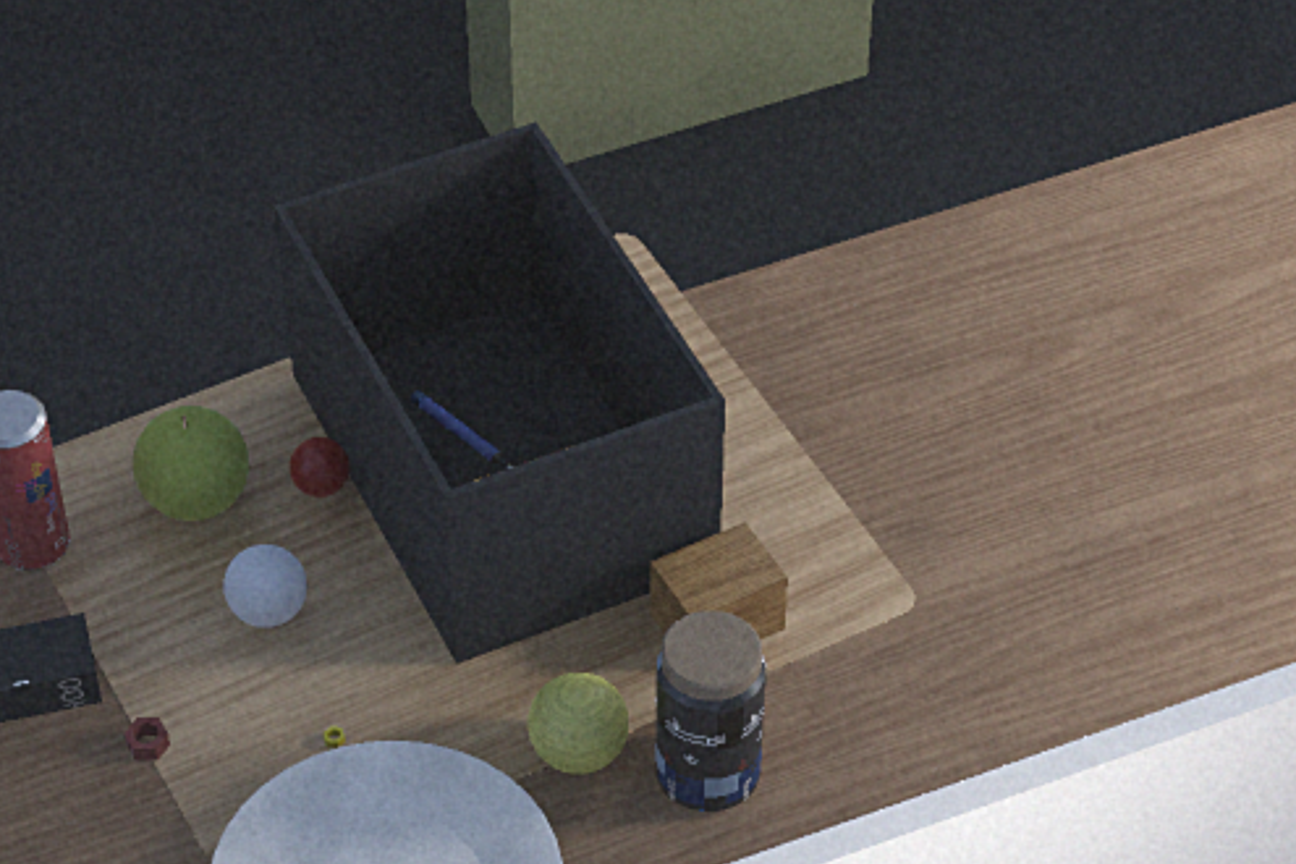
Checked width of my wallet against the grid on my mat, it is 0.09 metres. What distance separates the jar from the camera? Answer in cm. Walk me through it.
Actual size ≈ 6.6 cm
Opposite edges: (659, 709), (763, 712)
Size in the image = sqrt((763 - 659)^2 + (712 - 709)^2) = 104 px
Focal length ≈ 3260 px
Distance from the camera = focal length * actual size / size in the image = 3260 * 6.6 / 104 = 206.9 cm
